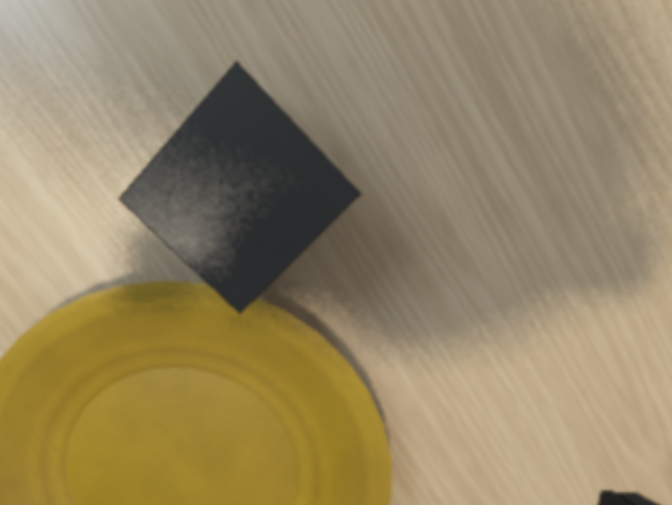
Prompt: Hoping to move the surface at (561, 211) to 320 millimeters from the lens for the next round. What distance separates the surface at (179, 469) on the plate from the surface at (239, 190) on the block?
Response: About 131 millimeters apart.

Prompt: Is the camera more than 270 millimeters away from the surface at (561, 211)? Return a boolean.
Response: false

